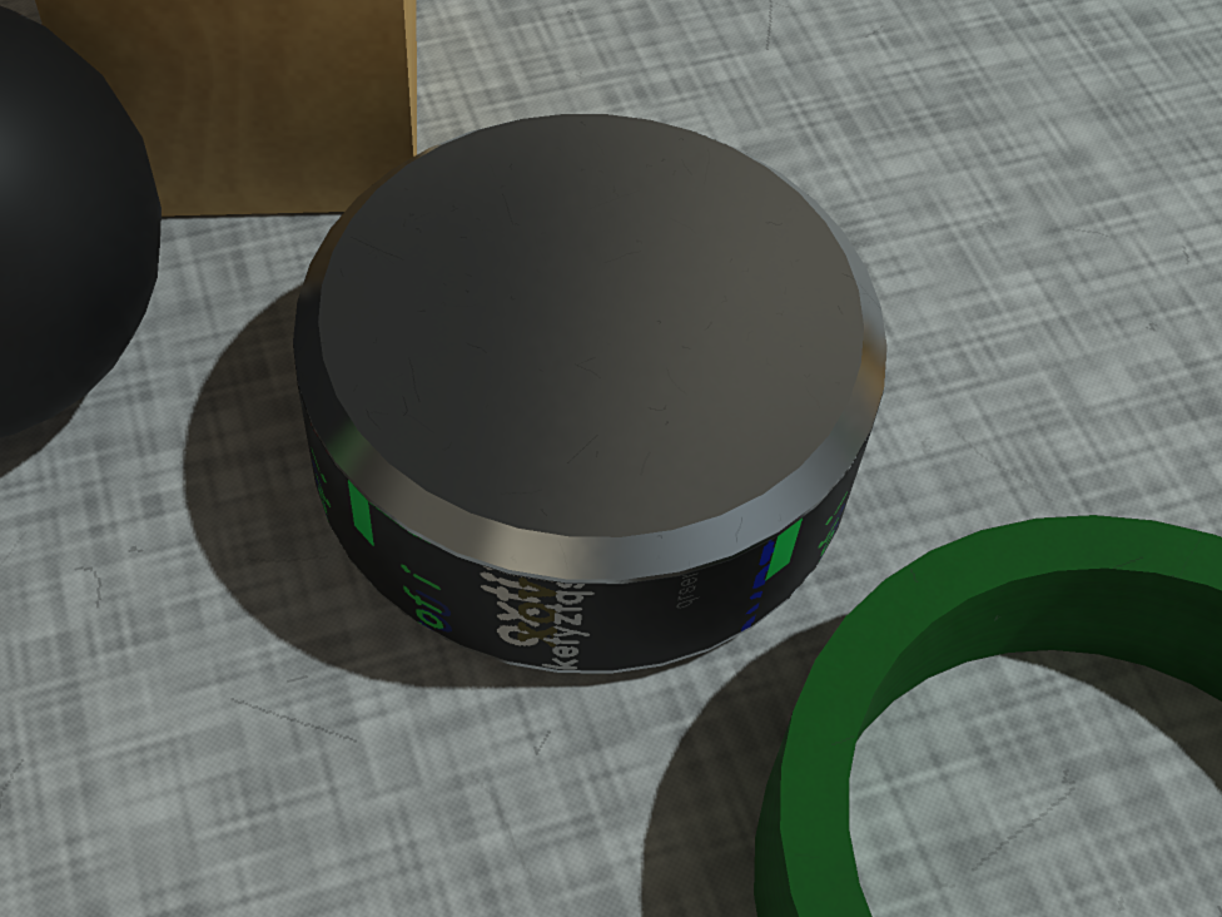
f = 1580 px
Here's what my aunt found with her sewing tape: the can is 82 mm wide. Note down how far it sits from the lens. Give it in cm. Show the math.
Actual size = 8.2 cm (as stated)
Endpoints: (298, 296), (853, 481)
Size in pixels = √((853 - 298)² + (481 - 296)²) = 585 px
Distance = focal length · actual size / size in pixels = 1580 · 8.2 / 585 = 22.1 cm
